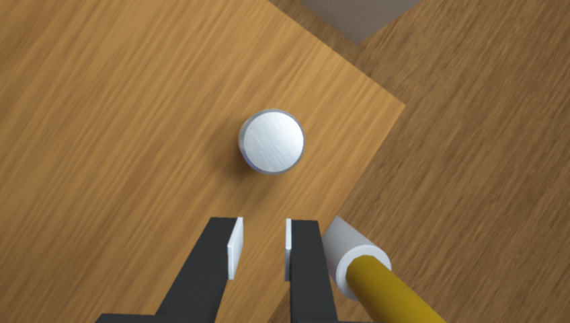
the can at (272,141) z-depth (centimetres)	34.9
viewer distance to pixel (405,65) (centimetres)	121.8
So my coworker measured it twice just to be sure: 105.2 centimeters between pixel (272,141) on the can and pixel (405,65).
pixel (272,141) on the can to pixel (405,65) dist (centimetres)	105.2
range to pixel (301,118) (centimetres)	46.4
